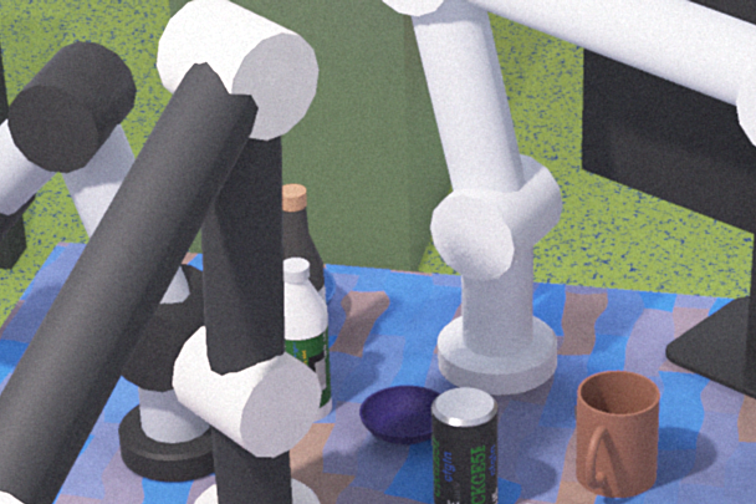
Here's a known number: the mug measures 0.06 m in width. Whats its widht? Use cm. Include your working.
True span = 6.0 cm, as given
So the width is 6.0 cm.
